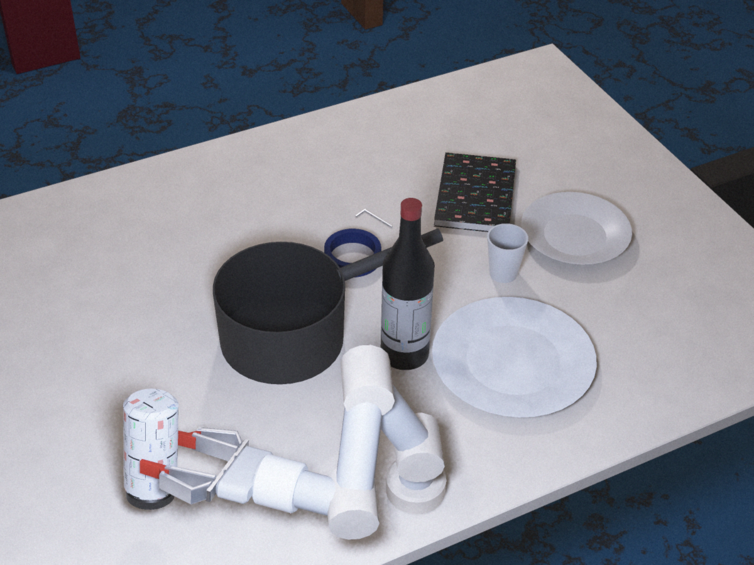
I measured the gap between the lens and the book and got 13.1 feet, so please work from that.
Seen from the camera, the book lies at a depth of 13.1 feet.
